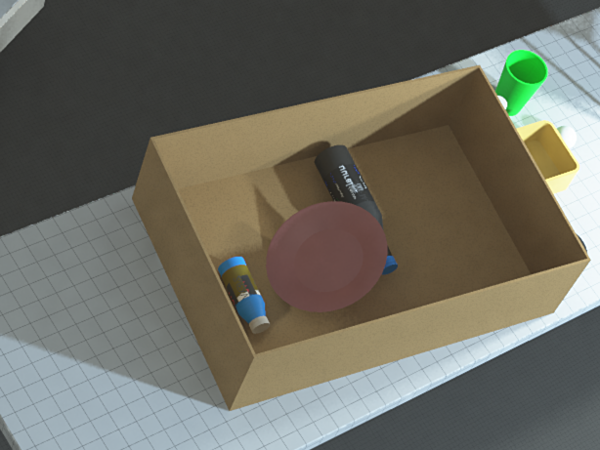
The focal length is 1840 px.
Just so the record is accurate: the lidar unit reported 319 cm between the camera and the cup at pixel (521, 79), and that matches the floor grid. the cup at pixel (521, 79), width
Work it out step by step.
Distance ≈ 319.0 cm, as given
Edges: (503, 69), (533, 93)
Span in the image = √((533 - 503)² + (93 - 69)²) = 38 px
Actual span = distance × span in the image / focal length = 319.0 × 38 / 1840 = 6.6 cm
